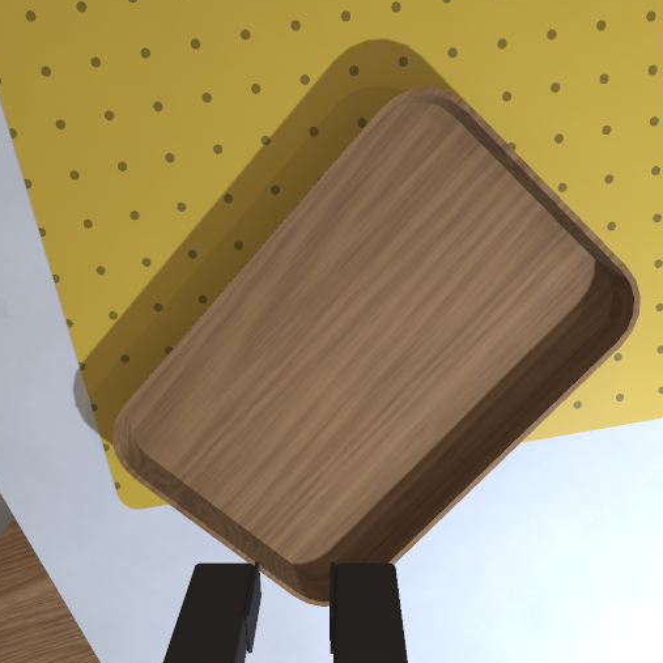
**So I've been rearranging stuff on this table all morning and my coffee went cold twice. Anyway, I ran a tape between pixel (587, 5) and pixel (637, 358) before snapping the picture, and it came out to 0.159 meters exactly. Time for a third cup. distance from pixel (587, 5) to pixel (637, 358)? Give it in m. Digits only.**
0.159

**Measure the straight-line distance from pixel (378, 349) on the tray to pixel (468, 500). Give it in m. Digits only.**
0.095

